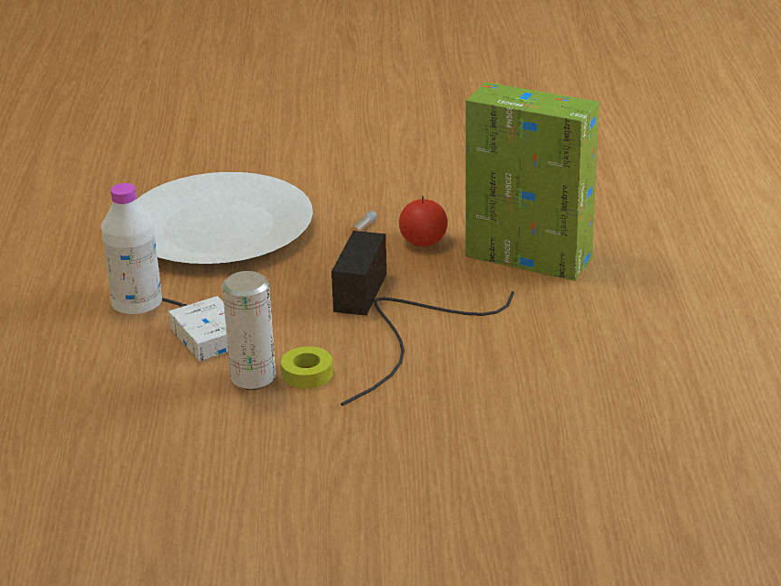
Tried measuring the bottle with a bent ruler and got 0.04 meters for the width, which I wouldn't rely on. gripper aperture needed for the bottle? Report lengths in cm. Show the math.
Distance from the camera ~ 202.1 cm
Opposite edges: (105, 251), (155, 245)
Size in pixels = sqrt((155 - 105)**2 + (251 - 245)**2) = 50 px
Focal length ~ 1640 px
Physical size = distance from the camera * size in pixels / focal length = 202.1 * 50 / 1640 = 6.2 cm
